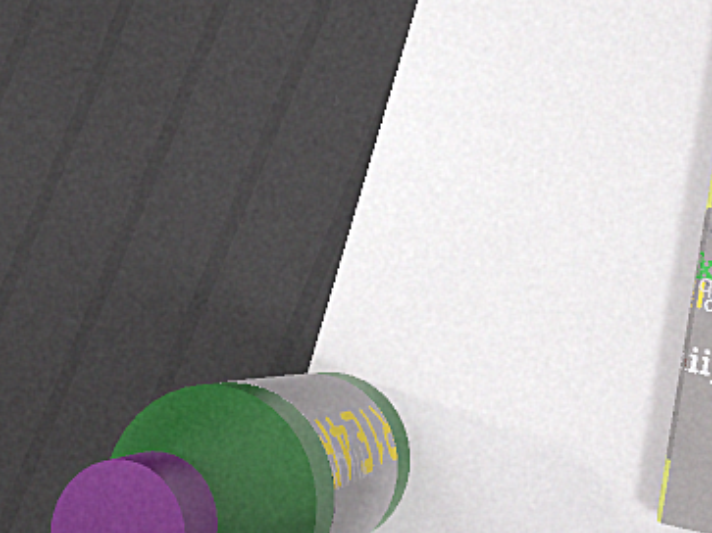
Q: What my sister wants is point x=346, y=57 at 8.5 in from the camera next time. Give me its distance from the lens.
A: 11.8 in
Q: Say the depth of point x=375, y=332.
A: 11.2 in
